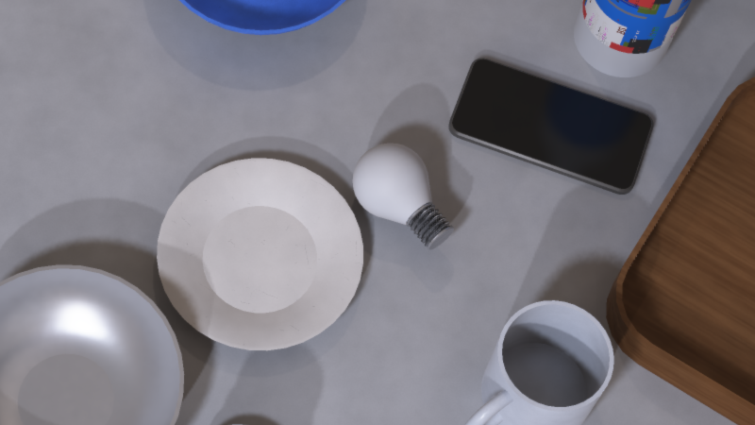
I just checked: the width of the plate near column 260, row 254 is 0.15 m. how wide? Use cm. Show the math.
Actual size = 15.0 cm (as stated)
So the width is 15.0 cm.
